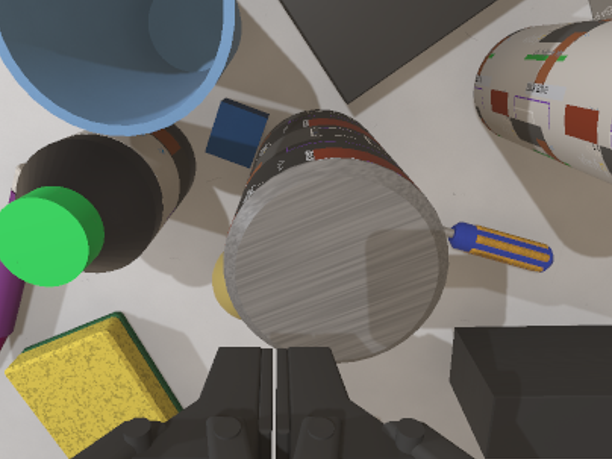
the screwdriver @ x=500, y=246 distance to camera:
252 mm
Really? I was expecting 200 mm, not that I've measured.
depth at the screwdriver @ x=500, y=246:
252 mm
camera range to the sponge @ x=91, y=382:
268 mm
